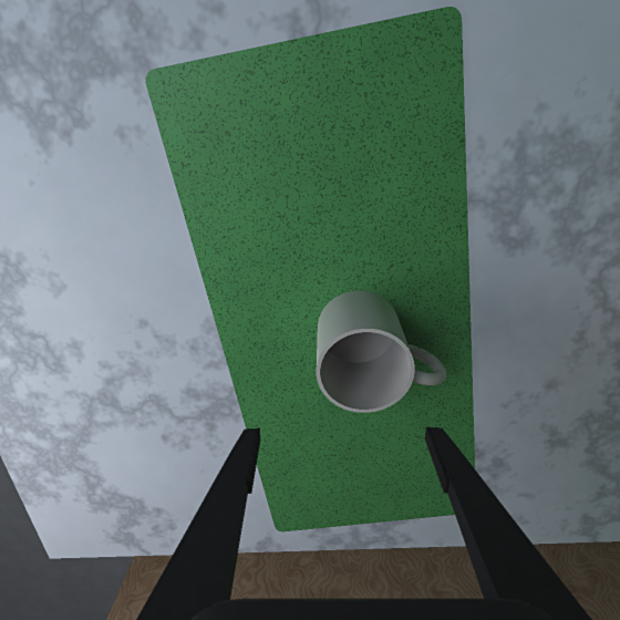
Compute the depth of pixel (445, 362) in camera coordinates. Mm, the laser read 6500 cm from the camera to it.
It looks closer to 41.3 cm, so I'd double-check that 6500 cm.
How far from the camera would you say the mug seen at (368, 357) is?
40.8 cm
